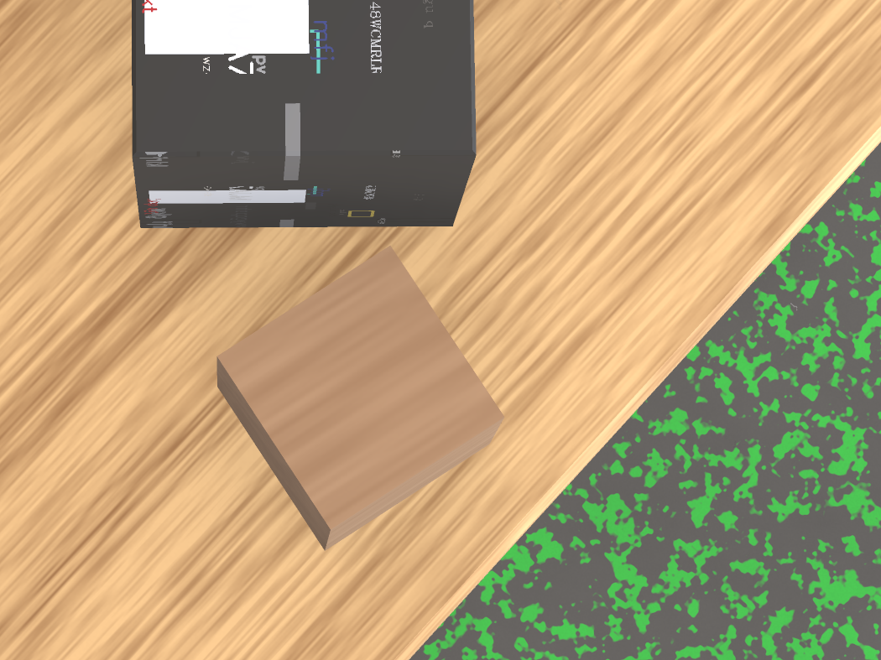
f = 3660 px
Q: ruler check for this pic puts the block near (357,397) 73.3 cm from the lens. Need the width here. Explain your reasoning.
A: Depth = 73.3 cm (your figure)
Endpoints: (264, 457), (451, 336)
Apparent size = sqrt((451 - 264)^2 + (457 - 336)^2) = 223 px
Actual size = depth * apparent size / focal length = 73.3 * 223 / 3660 = 4.5 cm
